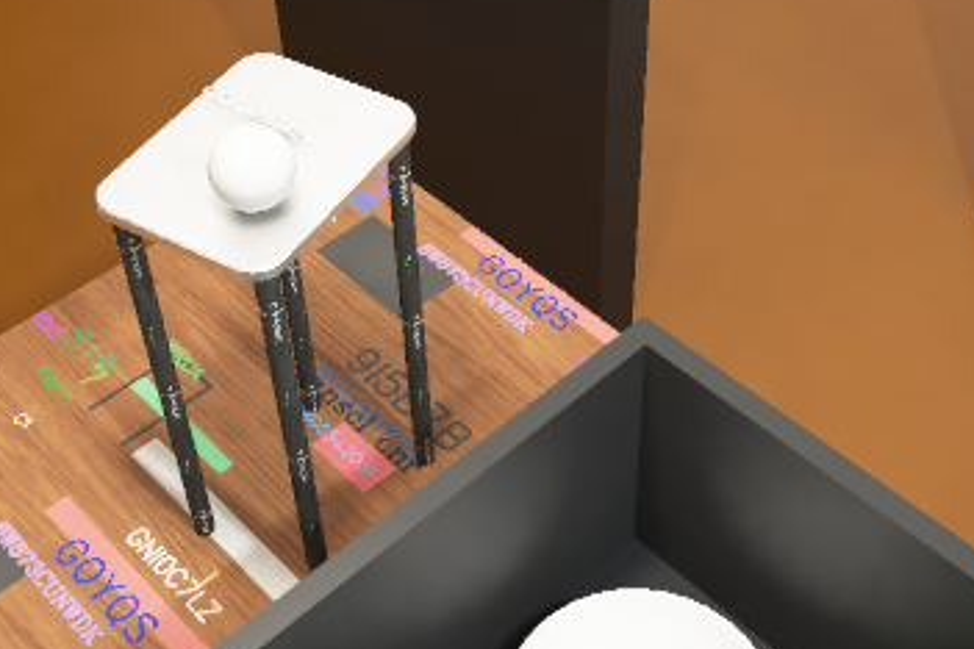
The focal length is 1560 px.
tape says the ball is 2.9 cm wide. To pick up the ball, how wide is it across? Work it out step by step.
Actual span = 2.9 cm (from the question)
Answer: 2.9 cm
